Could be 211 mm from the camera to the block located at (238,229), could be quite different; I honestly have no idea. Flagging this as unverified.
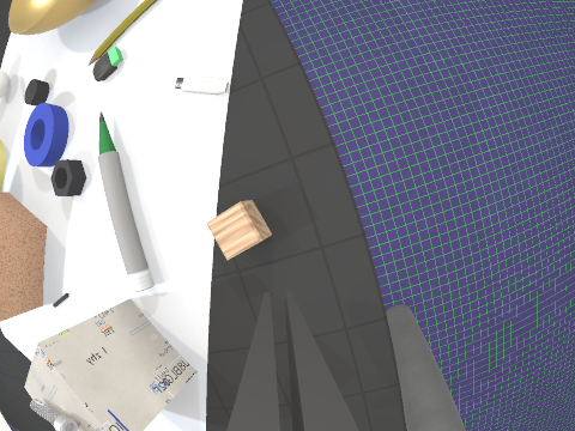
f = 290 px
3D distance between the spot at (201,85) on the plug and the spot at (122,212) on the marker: 106 mm
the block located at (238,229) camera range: 157 mm
